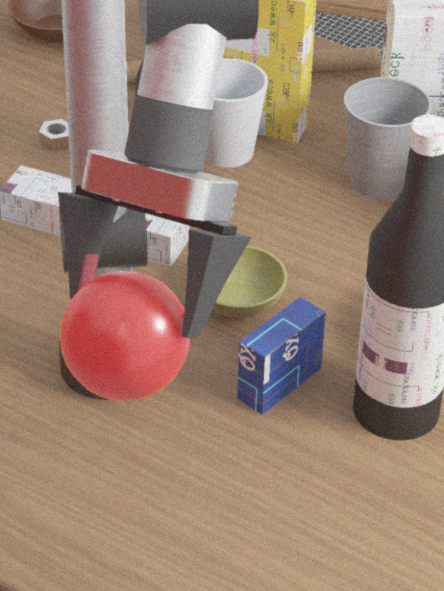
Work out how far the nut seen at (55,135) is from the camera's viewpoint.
168.1 centimeters
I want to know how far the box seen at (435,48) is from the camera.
162.2 centimeters
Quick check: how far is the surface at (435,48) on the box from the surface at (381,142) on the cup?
12.3 centimeters
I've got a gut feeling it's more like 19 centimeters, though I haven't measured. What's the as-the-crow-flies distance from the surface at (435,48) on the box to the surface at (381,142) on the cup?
12.3 centimeters
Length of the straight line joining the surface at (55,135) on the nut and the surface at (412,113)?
37.2 centimeters
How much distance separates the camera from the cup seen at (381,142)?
158.1 centimeters
